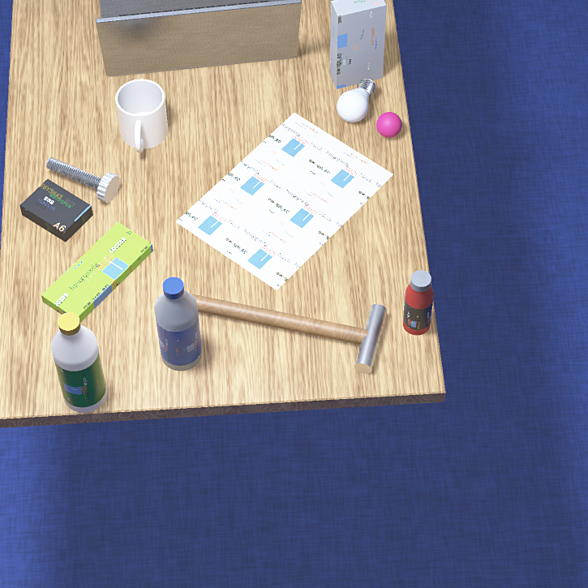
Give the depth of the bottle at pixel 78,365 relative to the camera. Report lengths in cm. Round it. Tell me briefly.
The bottle at pixel 78,365 sits 224 cm from the camera.
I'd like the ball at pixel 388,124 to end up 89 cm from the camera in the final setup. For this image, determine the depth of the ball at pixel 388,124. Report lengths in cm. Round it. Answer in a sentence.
The camera depth at the ball at pixel 388,124 is 260 cm.
